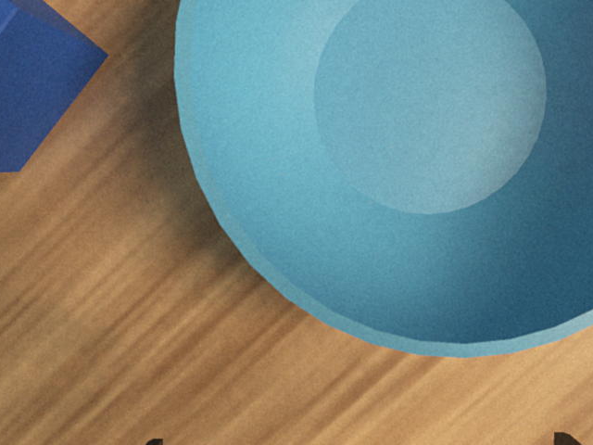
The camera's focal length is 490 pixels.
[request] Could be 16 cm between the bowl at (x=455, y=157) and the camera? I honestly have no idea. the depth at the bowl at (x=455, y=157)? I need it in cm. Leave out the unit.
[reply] 12.6
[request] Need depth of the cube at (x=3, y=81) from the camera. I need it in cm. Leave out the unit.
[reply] 10.3
